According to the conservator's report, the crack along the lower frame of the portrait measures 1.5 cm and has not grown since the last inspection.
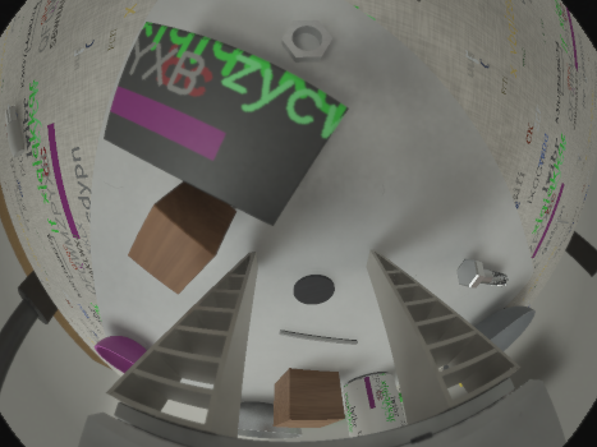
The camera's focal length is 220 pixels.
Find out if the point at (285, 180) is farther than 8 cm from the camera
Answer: no
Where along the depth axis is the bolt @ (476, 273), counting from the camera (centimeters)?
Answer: 11 cm
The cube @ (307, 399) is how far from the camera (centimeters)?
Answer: 16 cm
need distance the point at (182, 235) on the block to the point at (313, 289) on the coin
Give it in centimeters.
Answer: 8 cm
